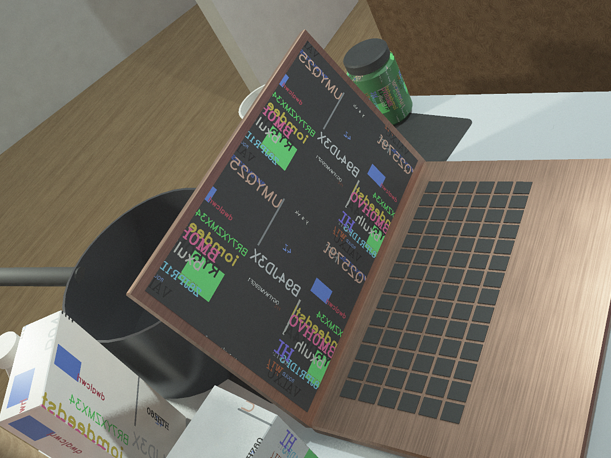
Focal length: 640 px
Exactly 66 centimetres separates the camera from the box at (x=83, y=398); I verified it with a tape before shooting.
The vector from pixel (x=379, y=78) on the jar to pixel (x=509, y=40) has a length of 51 centimetres.
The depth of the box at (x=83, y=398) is 66 centimetres.
